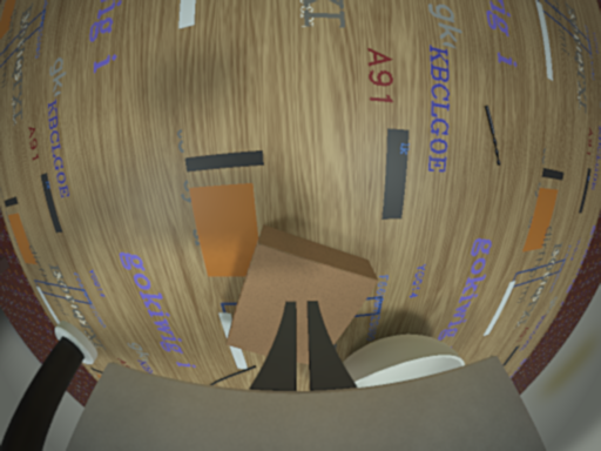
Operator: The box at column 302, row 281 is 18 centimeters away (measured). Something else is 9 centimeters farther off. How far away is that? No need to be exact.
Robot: 27 centimeters
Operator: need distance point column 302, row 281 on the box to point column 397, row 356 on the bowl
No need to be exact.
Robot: 12 centimeters
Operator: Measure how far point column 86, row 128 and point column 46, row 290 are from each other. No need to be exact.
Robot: 31 centimeters
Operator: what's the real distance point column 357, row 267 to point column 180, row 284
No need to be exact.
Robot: 17 centimeters
